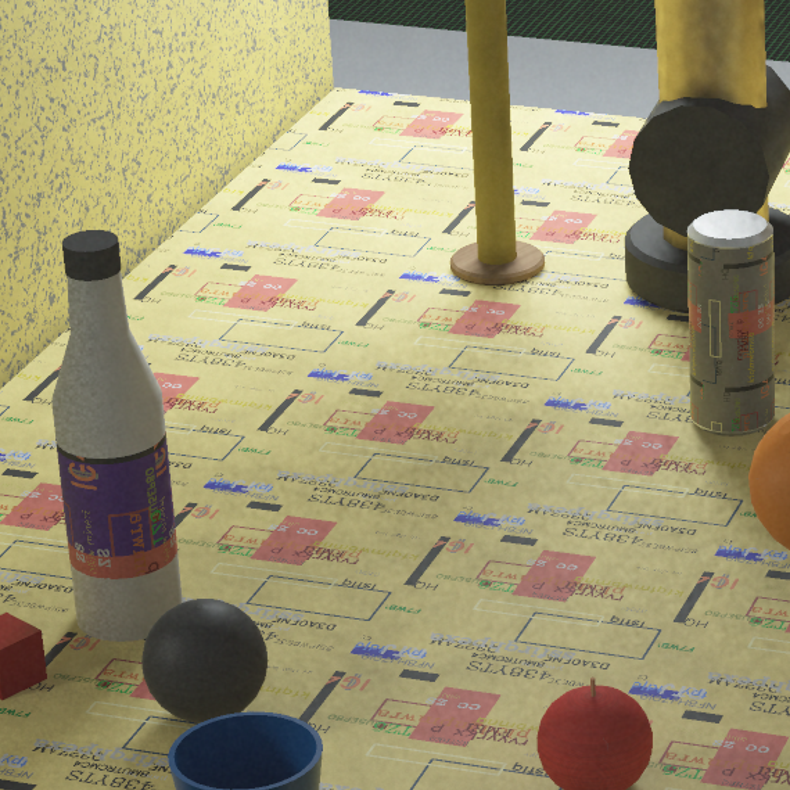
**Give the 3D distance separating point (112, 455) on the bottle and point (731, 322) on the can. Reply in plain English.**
Straight-line distance, point (112, 455) on the bottle to point (731, 322) on the can: 1.4 feet.

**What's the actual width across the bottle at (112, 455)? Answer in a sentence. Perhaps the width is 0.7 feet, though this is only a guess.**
The bottle at (112, 455) has a width of 0.2 feet.

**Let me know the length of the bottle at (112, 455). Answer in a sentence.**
Along its longest axis, the bottle at (112, 455) measures 0.8 feet.

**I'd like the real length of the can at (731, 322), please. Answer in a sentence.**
The true length of the can at (731, 322), not its pixel size, is 0.5 feet.

